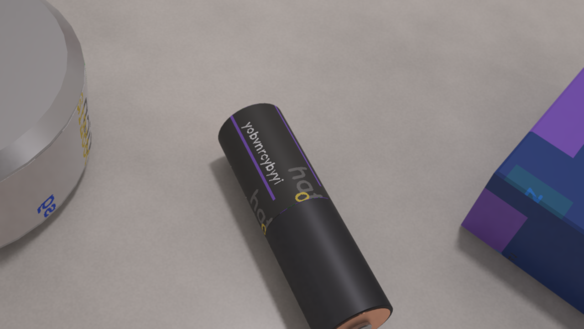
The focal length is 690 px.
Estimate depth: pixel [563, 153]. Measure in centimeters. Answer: 19.9
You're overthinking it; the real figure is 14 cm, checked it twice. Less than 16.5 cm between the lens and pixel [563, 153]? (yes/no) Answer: yes
